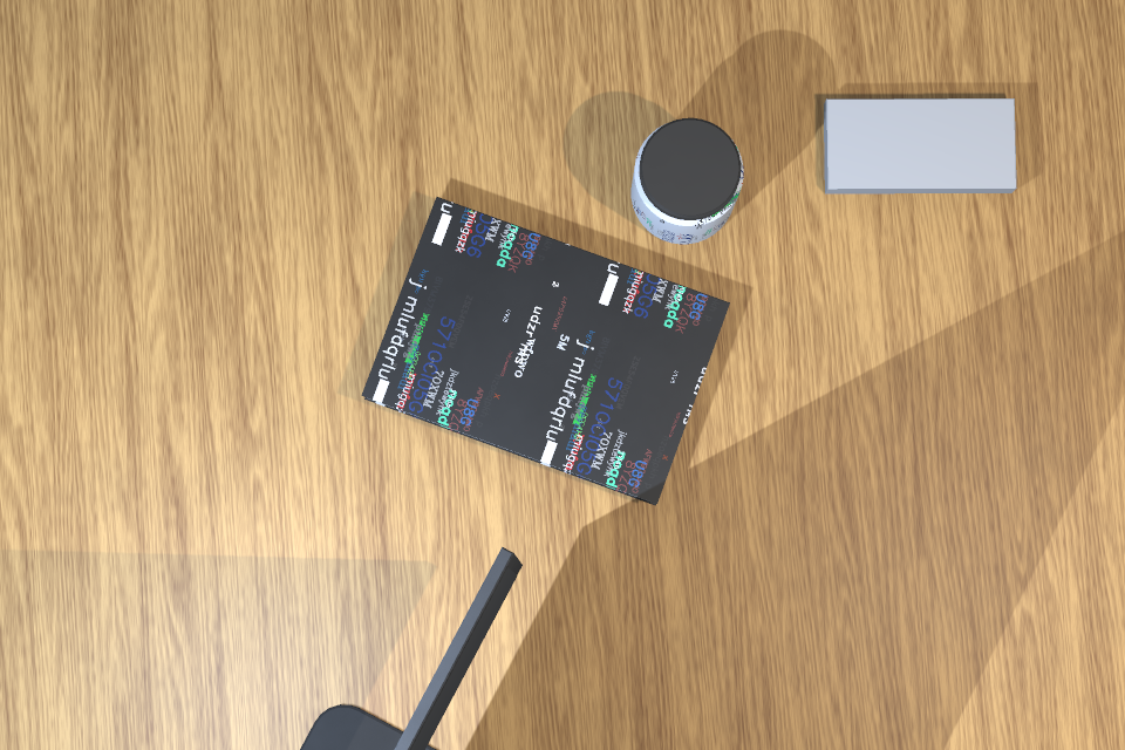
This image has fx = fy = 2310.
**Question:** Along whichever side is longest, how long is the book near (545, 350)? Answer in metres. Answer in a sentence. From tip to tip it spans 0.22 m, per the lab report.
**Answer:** The true length of the book near (545, 350), not its pixel size, is 0.22 m.

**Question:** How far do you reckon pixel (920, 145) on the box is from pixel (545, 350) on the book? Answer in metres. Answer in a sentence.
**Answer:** A string stretched from pixel (920, 145) on the box to pixel (545, 350) on the book would measure 0.31 m.

